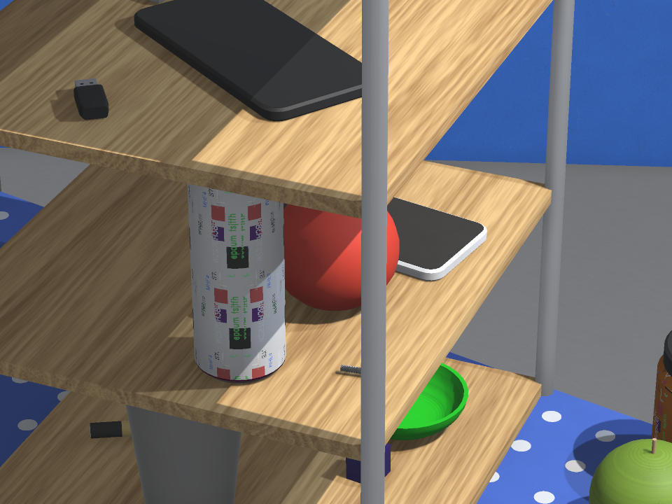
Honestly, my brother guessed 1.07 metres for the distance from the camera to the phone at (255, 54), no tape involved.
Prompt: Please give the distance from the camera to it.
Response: 1.31 metres

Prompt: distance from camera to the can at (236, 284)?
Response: 1.27 metres

